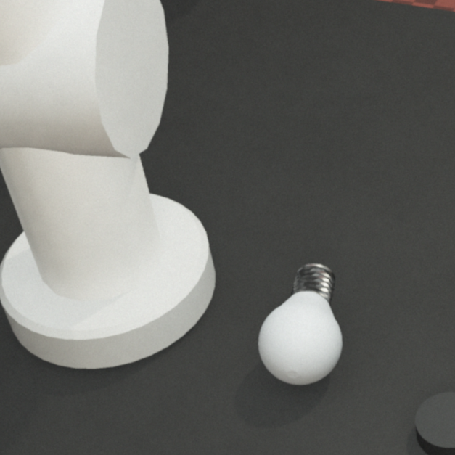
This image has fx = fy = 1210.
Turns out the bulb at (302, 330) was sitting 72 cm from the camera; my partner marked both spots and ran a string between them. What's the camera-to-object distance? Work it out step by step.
Distance ≈ 72.0 cm (given)
No estimate is needed, so the answer is 72.0 cm.
